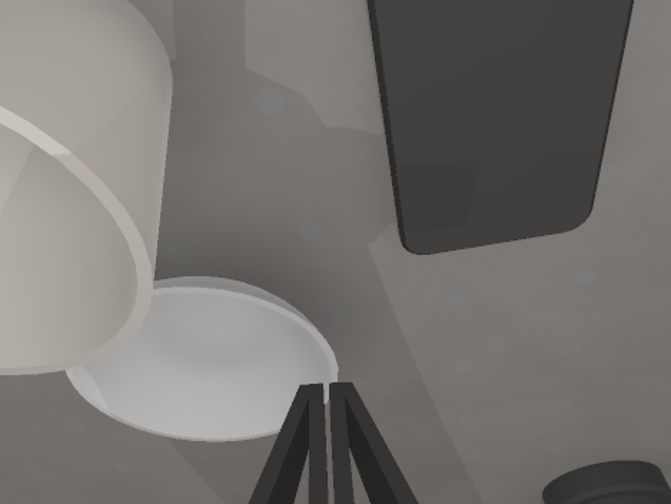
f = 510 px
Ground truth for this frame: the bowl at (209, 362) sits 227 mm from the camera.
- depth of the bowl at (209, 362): 227 mm.
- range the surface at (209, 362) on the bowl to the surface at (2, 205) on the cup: 120 mm.
